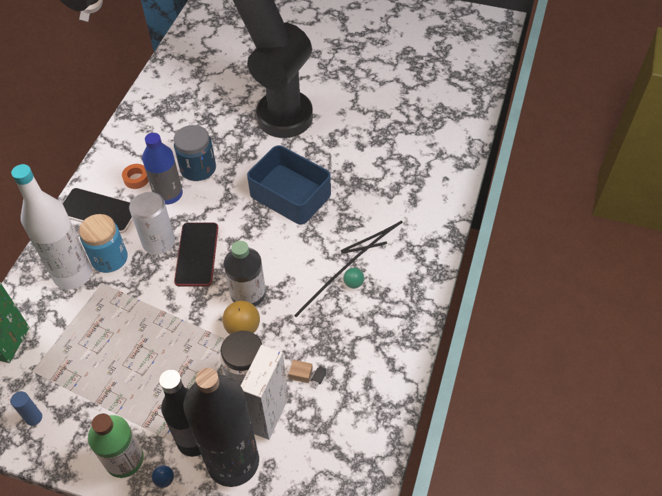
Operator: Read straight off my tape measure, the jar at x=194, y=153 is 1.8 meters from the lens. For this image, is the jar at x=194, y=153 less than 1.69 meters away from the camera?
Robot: no
